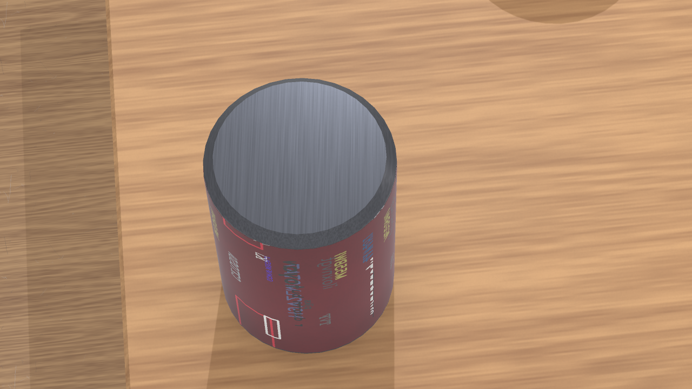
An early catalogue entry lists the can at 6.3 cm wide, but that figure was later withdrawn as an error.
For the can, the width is 7.1 cm.
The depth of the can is 68.4 cm.
